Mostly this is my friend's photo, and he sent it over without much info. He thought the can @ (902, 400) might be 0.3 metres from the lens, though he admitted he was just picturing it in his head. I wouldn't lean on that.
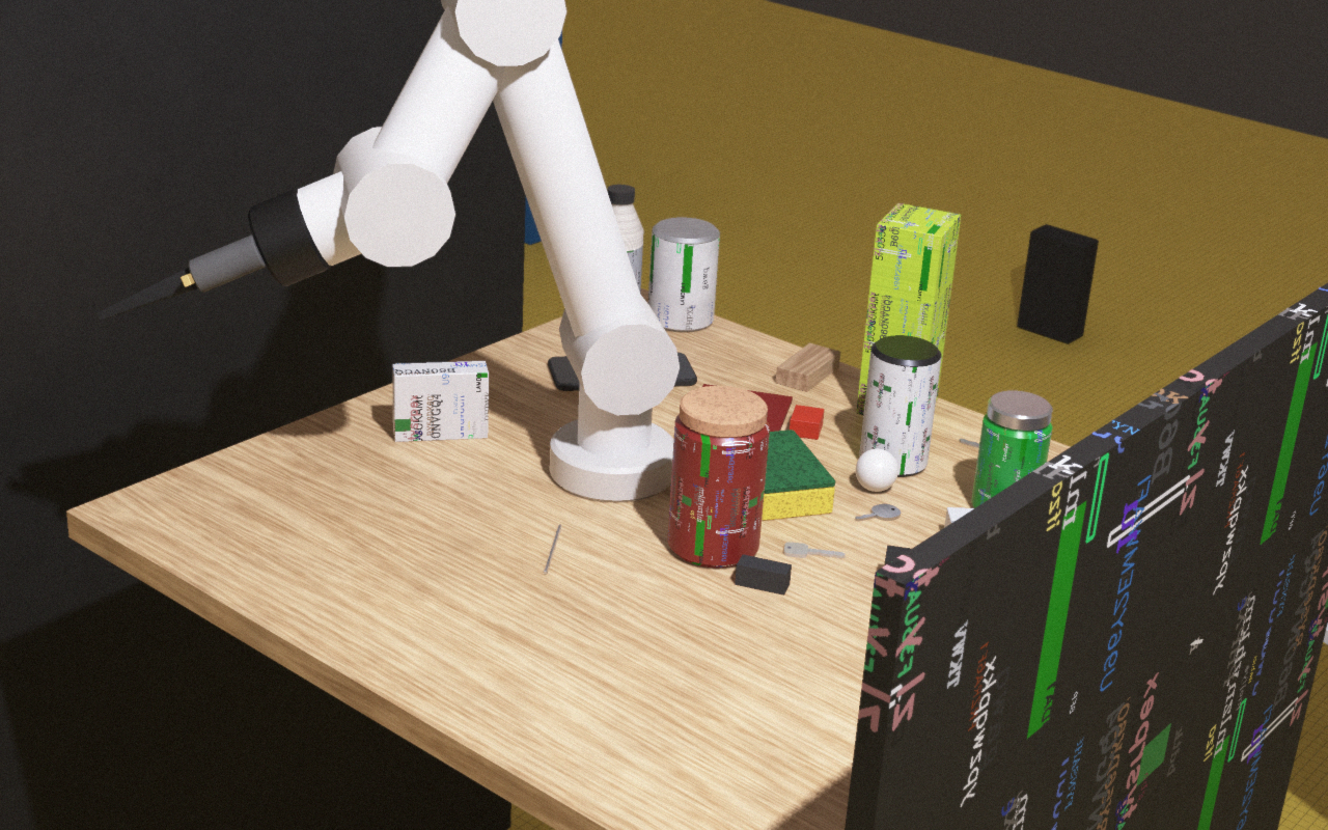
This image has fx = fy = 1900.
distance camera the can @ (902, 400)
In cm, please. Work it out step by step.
Actual span ≈ 6.4 cm
Endpoints: (866, 402), (934, 409)
Span in pixels = √((934 − 866)² + (409 − 402)²) = 68 px
Depth = focal length × actual span / span in pixels = 1900 × 6.4 / 68 = 178.8 cm
